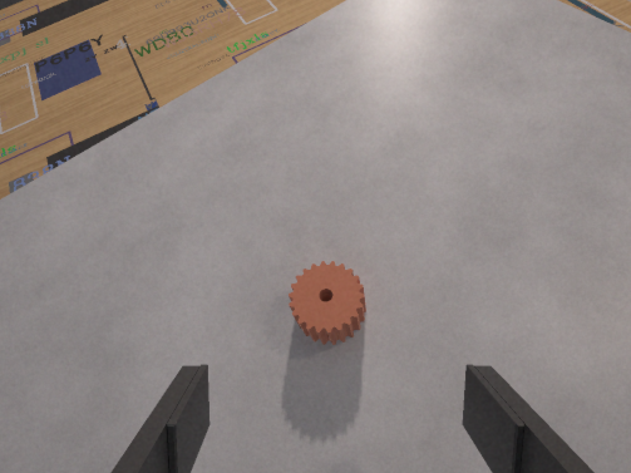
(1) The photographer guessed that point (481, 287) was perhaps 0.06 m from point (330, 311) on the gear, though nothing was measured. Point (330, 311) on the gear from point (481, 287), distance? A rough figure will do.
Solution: 0.08 m
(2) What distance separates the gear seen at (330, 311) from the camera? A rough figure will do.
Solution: 0.2 m
